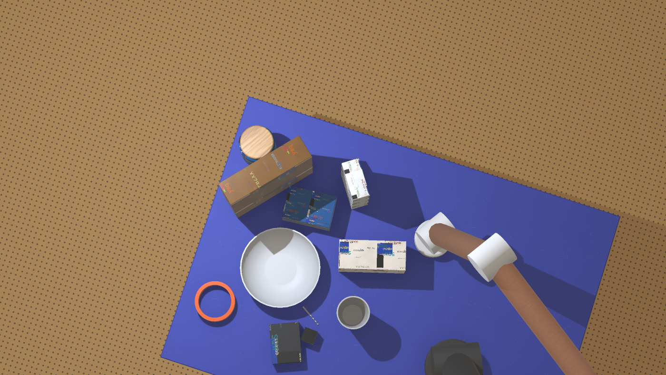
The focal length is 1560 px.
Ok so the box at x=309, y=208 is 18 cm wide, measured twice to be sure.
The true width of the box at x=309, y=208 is 18 cm.
